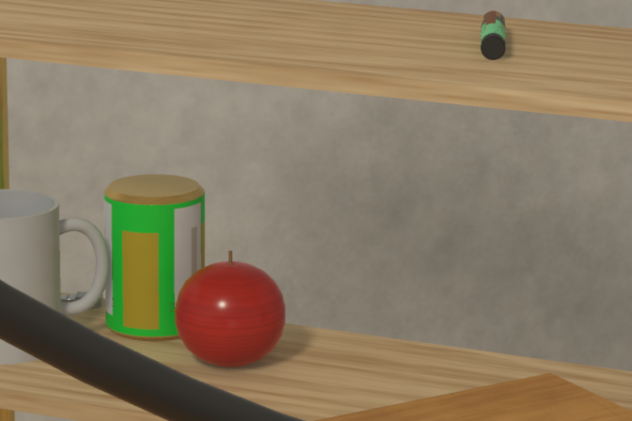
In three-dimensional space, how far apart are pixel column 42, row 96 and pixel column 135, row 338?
That's roughly 117.4 cm.
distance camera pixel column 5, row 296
Around 50.5 cm.
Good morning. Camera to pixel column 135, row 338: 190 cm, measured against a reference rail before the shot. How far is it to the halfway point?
That comes to 95 cm.
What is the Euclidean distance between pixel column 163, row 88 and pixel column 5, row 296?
Straight line: 260.2 cm.
